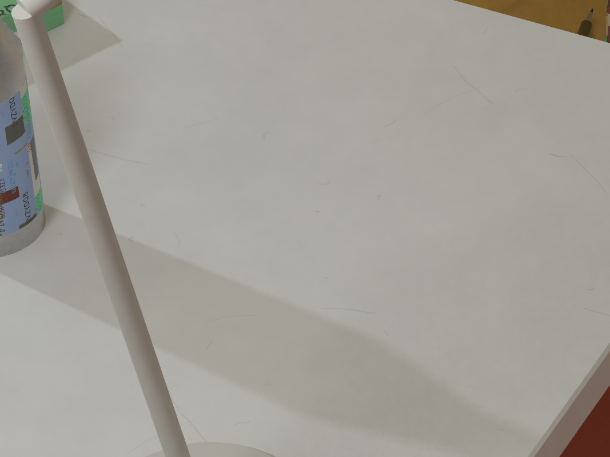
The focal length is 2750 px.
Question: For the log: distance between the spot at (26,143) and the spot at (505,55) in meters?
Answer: 0.33 metres.

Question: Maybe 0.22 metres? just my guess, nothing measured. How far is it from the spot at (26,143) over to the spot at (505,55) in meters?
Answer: 0.33 metres.

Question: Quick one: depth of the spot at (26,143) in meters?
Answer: 1.54 metres.

